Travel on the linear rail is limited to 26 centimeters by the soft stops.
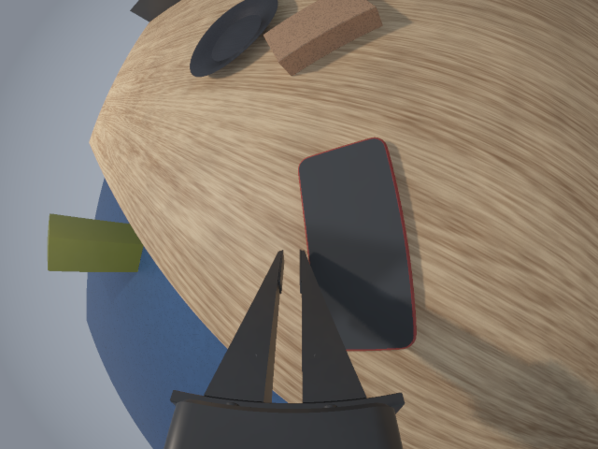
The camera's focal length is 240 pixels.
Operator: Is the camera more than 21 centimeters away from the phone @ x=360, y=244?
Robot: nope
